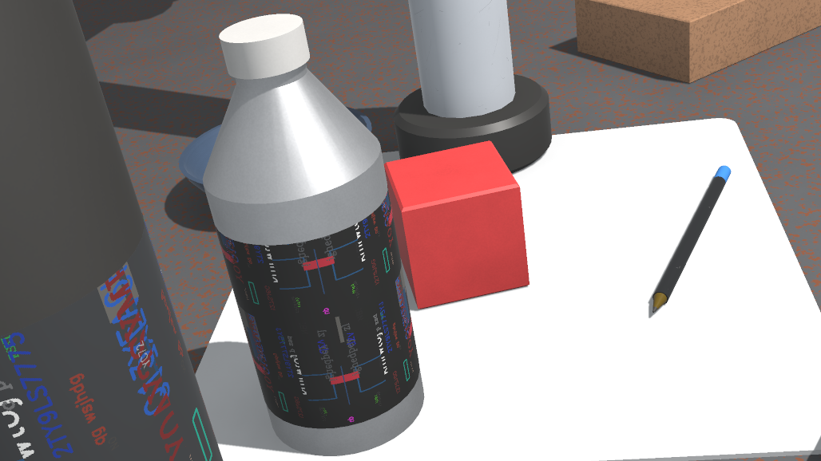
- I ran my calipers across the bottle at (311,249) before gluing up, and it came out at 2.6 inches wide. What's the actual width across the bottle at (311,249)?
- 2.6 inches
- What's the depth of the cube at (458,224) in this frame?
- about 19 inches
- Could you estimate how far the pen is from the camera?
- about 20.1 inches
